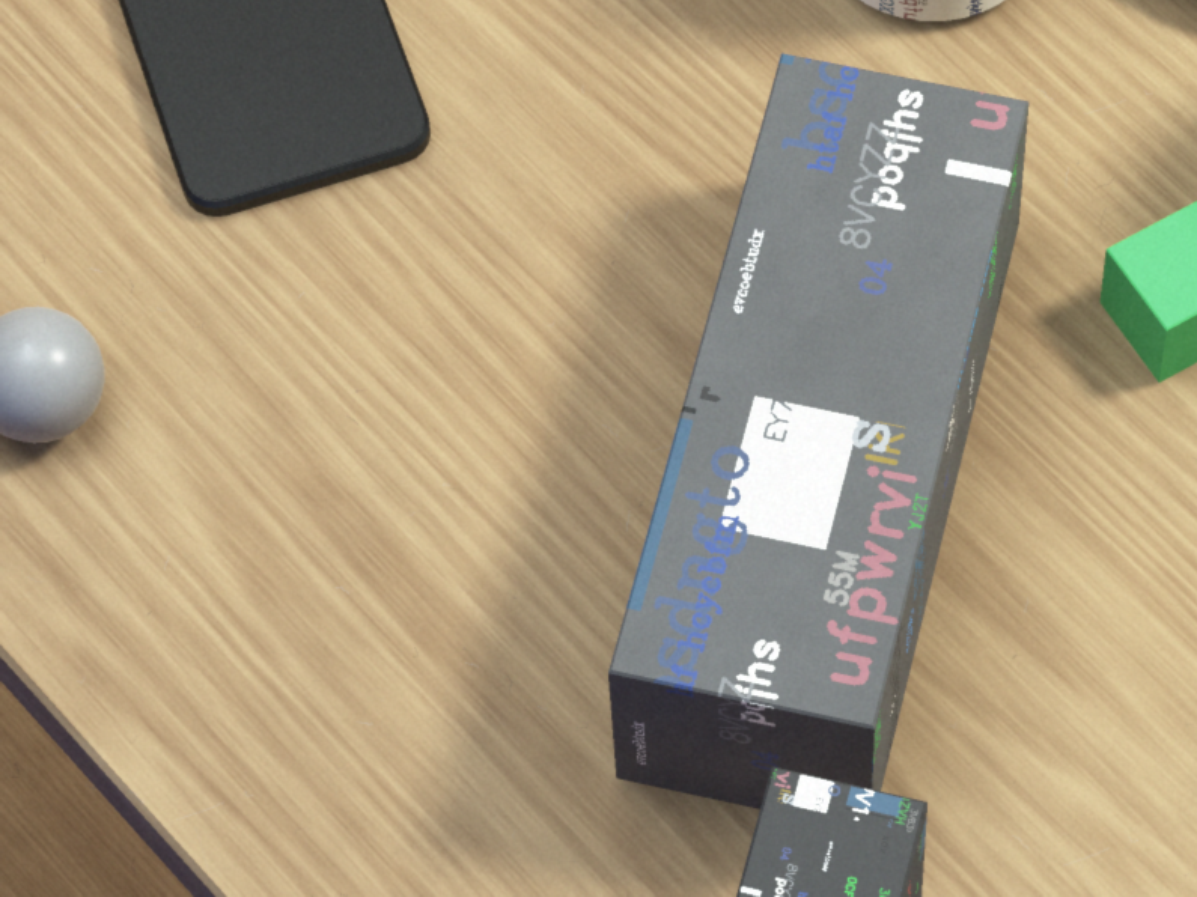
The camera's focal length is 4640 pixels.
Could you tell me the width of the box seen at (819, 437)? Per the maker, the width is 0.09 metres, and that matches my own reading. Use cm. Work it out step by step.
Real span ~ 9.0 cm (your figure)
So the width is 9.0 cm.
